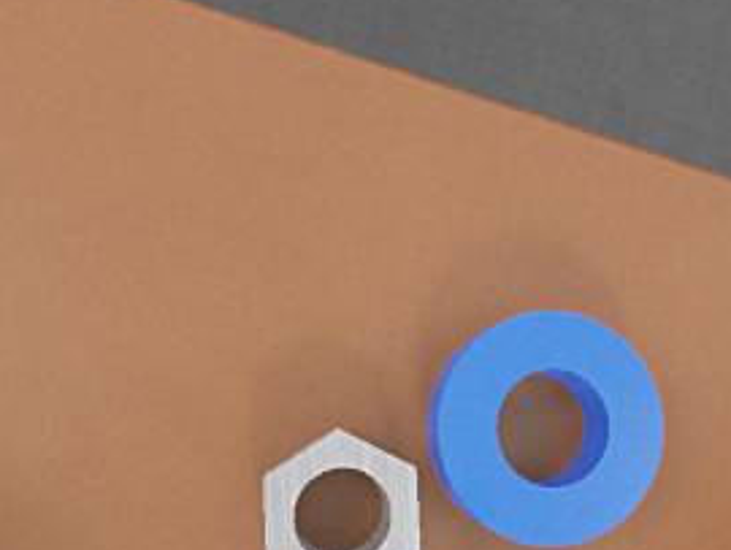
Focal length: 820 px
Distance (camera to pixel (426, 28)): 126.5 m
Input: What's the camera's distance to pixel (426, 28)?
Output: I think there's been a mix-up: it looks like 126.5 centimetres, not 126.5 m.
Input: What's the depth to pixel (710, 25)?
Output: 131.3 centimetres
